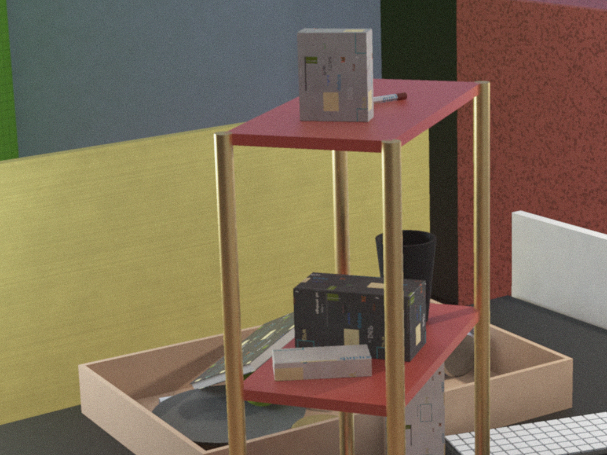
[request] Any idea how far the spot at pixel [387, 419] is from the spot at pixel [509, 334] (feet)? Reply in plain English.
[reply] They're about 2.8 feet apart.
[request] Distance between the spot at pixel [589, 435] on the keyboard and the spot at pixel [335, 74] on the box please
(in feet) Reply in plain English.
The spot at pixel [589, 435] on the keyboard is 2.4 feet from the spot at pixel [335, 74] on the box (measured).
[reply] Straight line: 2.4 feet.
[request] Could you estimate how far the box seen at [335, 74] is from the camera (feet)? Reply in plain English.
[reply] 4.7 feet from the camera.
